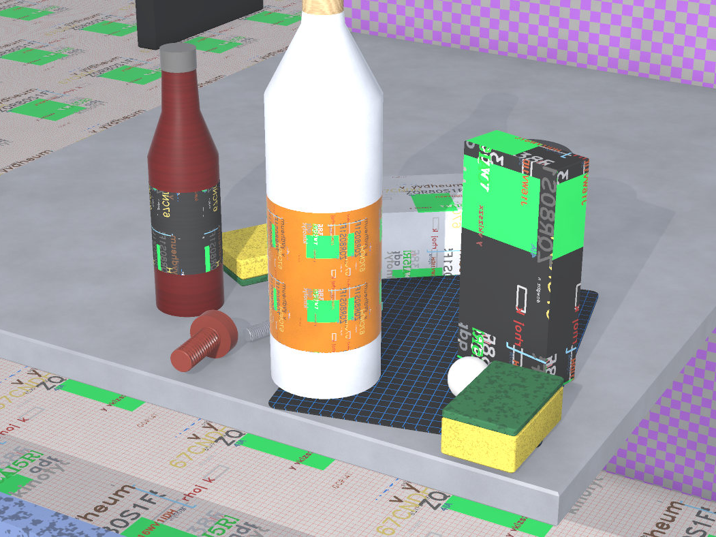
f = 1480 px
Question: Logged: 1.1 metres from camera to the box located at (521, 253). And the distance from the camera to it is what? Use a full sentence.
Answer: Measured from the camera, the box located at (521, 253) is 1.1 metres away.

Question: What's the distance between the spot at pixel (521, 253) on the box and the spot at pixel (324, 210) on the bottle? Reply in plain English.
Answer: Straight-line distance, the spot at pixel (521, 253) on the box to the spot at pixel (324, 210) on the bottle: 0.154 metres.

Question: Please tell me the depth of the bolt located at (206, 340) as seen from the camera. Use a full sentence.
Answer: The range from the camera to the bolt located at (206, 340) is 1.161 metres.

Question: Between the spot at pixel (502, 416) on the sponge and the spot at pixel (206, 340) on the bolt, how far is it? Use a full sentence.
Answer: Taking depth into account, the spot at pixel (206, 340) on the bolt and the spot at pixel (502, 416) on the sponge are 0.261 metres apart.

